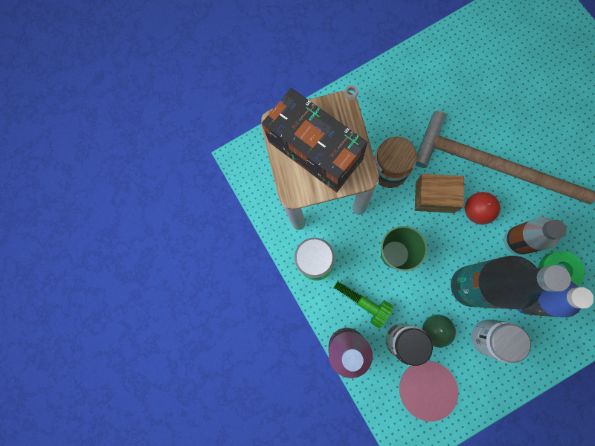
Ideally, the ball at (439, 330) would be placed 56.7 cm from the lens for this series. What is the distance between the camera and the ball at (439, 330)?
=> 73 cm
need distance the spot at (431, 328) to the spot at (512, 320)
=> 16.4 cm
